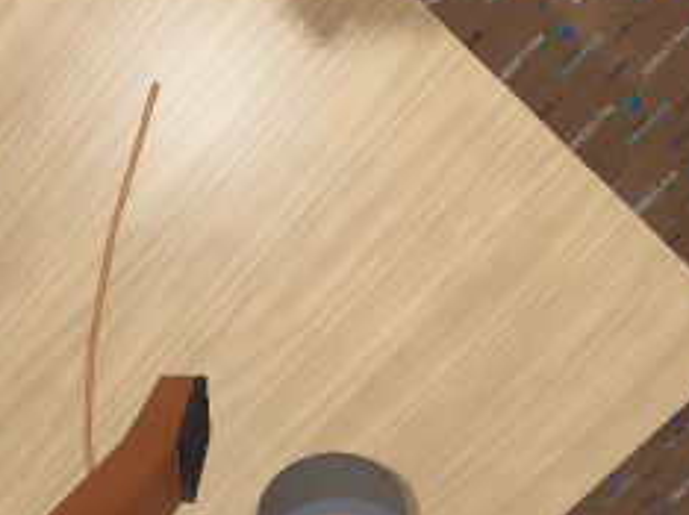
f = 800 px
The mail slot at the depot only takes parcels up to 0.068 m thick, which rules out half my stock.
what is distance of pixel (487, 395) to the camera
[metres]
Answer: The camera is 0.515 m from pixel (487, 395).
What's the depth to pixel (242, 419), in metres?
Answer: Close to 0.506 m.
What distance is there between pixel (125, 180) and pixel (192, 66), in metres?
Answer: I'd say 0.074 m.
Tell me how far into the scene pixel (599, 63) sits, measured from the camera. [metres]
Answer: Maybe 1.221 m.
